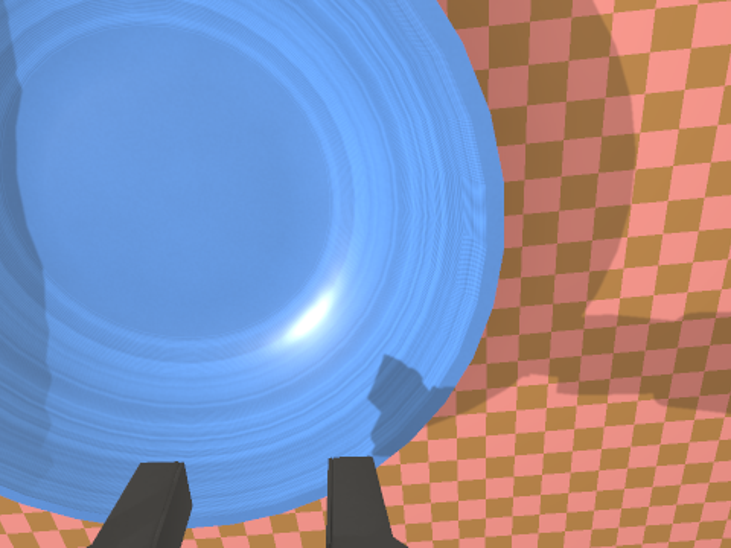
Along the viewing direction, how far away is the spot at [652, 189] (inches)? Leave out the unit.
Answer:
5.4
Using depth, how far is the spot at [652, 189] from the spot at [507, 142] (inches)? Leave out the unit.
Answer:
1.4
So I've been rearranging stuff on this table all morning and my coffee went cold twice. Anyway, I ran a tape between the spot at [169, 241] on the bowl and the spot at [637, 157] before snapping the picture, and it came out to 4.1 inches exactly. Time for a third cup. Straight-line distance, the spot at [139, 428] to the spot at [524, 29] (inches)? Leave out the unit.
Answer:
4.8
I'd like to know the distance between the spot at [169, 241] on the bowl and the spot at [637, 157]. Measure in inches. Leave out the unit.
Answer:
4.1
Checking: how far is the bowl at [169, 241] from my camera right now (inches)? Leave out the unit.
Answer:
5.1
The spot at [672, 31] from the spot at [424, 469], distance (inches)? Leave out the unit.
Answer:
4.8
